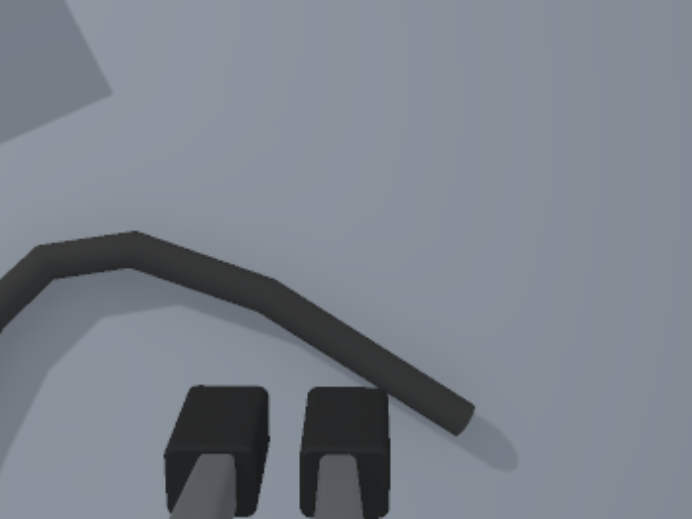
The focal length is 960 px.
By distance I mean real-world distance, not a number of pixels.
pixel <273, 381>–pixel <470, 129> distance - 6 cm
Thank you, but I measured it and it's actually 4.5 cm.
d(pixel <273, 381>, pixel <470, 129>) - 4.5 cm
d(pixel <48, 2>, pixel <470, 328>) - 7.2 cm
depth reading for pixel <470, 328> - 13.2 cm
